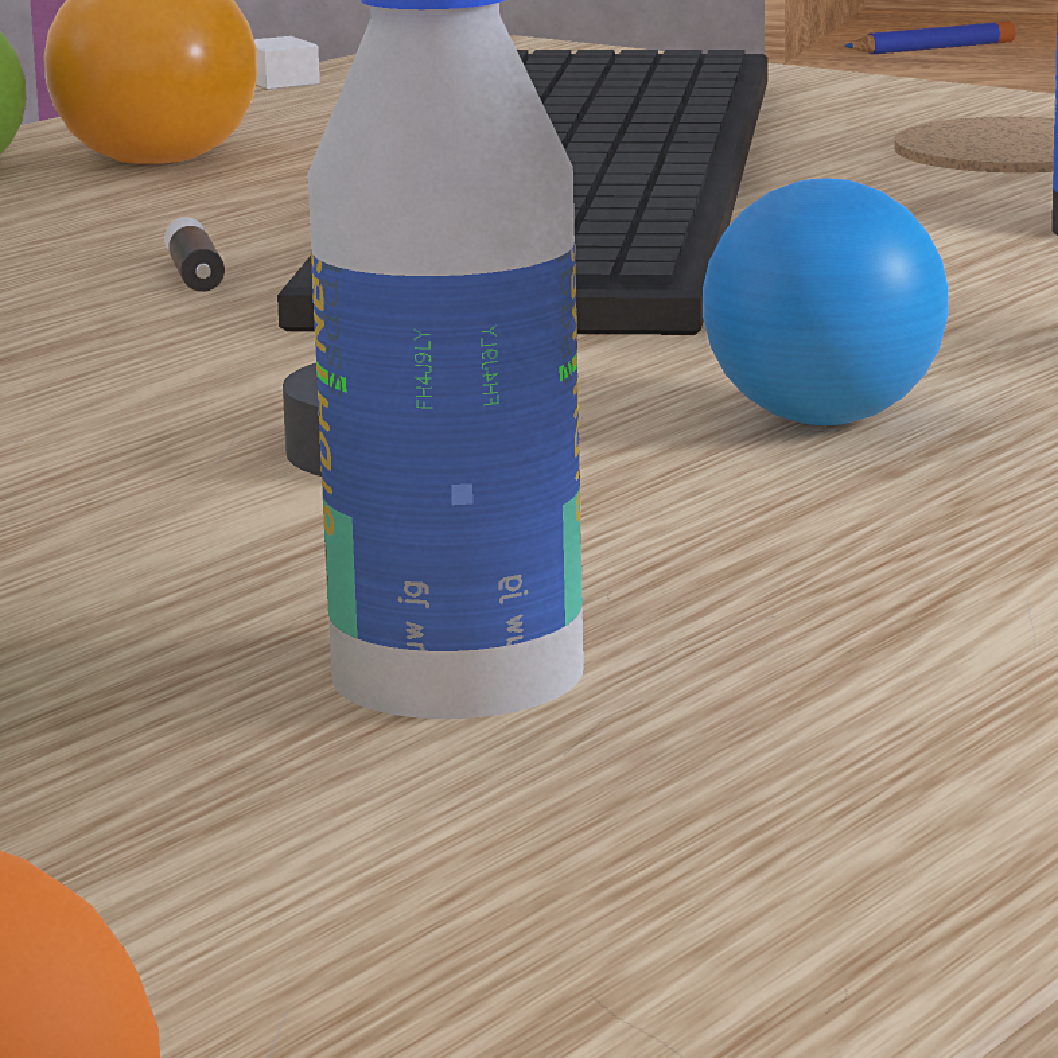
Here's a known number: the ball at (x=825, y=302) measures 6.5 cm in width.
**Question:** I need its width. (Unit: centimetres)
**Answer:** That's given as 6.5 cm.

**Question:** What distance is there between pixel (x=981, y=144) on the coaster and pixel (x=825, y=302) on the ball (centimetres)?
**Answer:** It comes to 40.7 cm.

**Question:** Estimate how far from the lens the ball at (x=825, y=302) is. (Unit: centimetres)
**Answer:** The depth is 79.5 cm.

